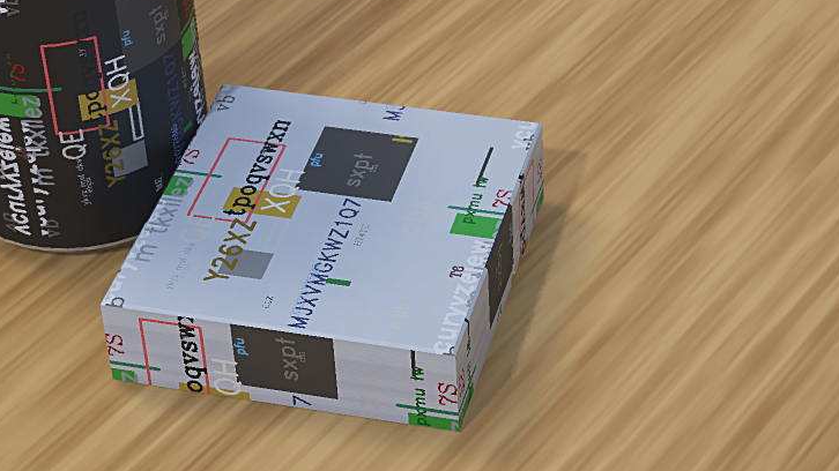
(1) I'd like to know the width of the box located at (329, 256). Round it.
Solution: Approximately 9 centimeters.
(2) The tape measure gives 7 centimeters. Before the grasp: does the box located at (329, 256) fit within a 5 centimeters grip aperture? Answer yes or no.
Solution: no
